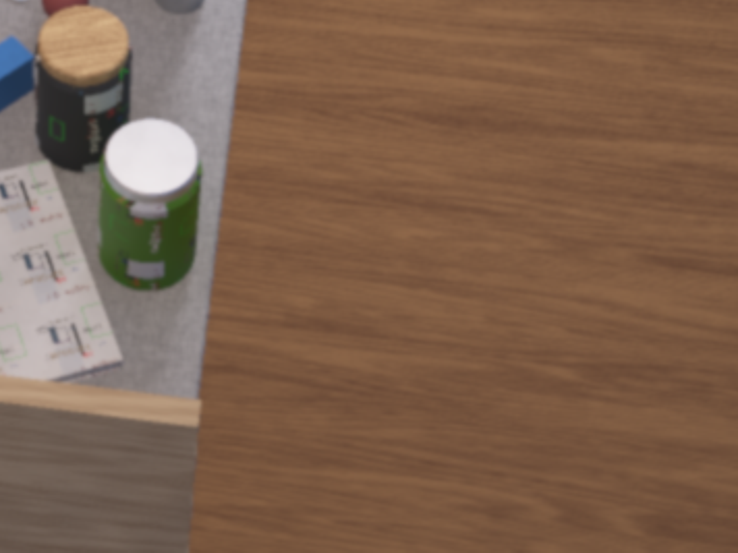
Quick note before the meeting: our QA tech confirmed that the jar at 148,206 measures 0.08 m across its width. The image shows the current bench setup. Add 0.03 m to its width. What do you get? 0.11 m
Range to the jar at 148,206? about 2.21 m
